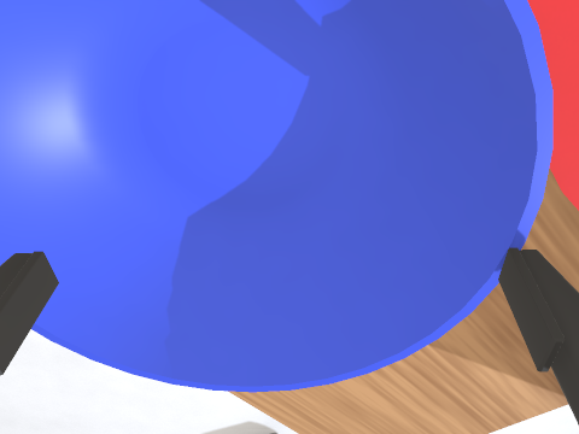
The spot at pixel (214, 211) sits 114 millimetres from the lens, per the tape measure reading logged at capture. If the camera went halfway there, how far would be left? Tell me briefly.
It works out to 57 millimetres.

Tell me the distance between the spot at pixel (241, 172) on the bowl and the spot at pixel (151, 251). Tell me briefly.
It comes to 30 millimetres.

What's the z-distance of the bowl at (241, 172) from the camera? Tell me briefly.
The depth is 107 millimetres.

